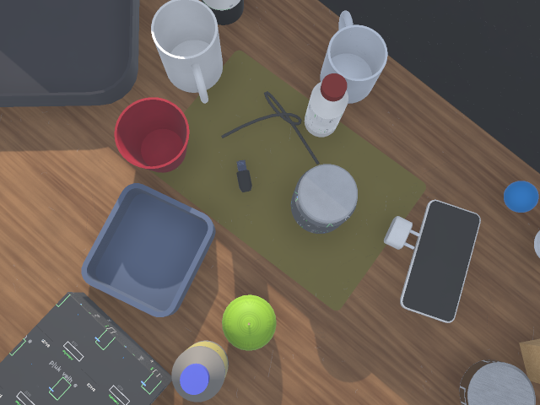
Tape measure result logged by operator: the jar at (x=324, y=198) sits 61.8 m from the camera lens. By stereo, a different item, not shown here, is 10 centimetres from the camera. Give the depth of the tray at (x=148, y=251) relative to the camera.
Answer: roughly 69.3 centimetres
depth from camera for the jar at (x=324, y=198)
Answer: 61.8 m can't be right. It looks like about 61.8 centimetres.
